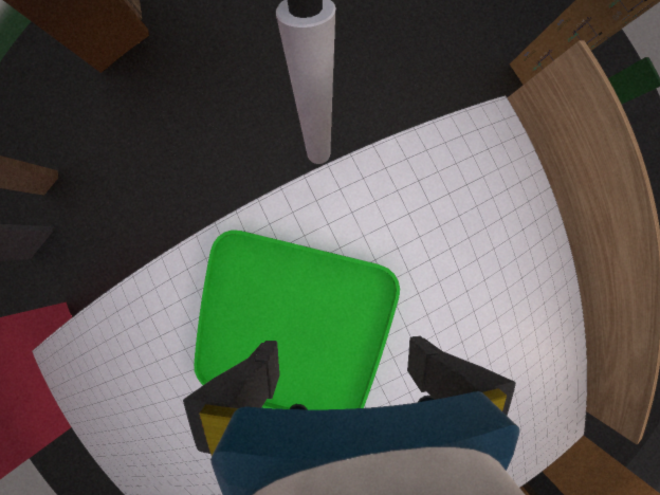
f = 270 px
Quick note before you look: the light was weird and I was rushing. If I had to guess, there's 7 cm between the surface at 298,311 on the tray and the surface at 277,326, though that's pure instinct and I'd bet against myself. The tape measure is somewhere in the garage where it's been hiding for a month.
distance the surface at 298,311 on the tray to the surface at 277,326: 3 cm
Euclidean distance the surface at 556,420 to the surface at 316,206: 61 cm
